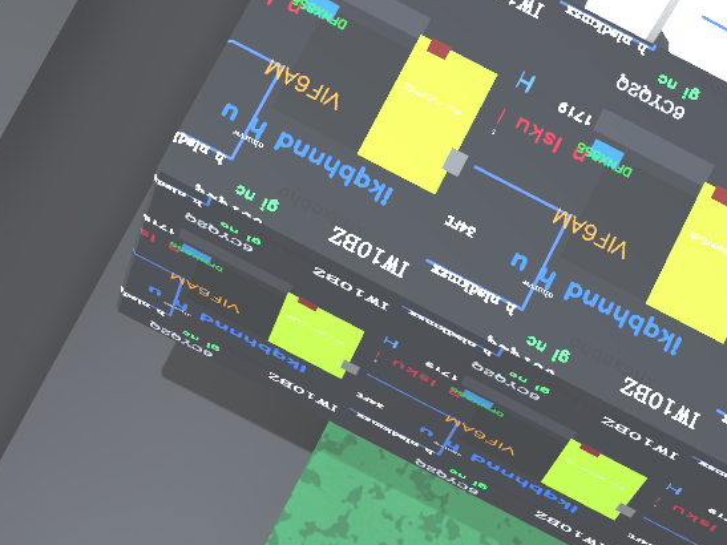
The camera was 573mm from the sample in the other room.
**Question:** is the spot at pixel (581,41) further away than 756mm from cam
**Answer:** Nope

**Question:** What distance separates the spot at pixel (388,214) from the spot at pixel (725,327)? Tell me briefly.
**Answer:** Going straight from the spot at pixel (388,214) to the spot at pixel (725,327) covers 60mm.

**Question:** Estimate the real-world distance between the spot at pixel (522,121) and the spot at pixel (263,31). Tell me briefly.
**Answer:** As the crow flies, the spot at pixel (522,121) to the spot at pixel (263,31) is 47mm.

